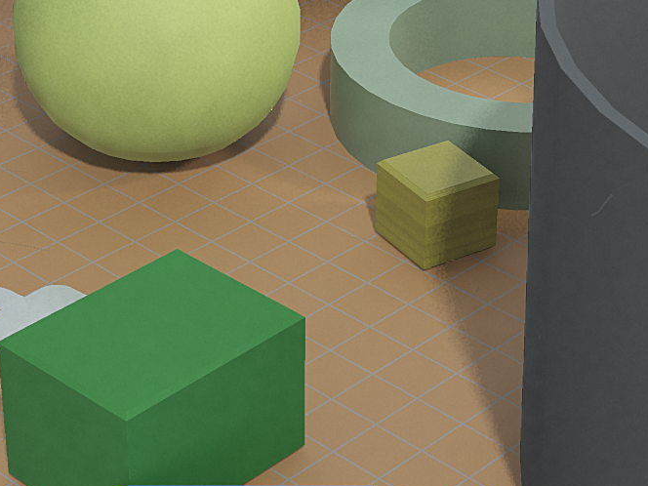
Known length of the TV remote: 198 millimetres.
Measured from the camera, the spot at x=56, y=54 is 546 millimetres away.
